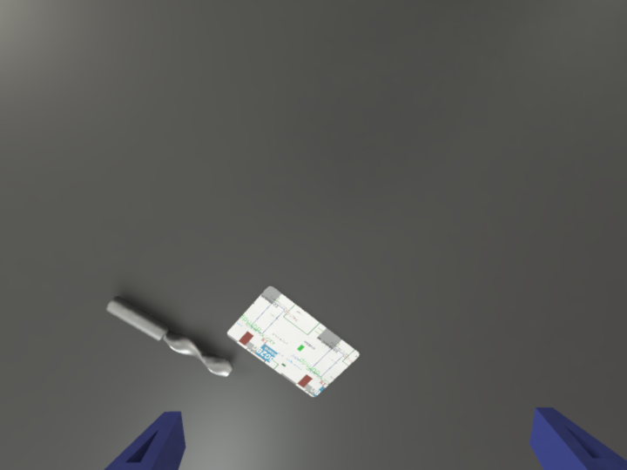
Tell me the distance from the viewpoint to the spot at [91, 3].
24.5 cm
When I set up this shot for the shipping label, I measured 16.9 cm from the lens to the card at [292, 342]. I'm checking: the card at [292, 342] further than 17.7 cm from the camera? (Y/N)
N
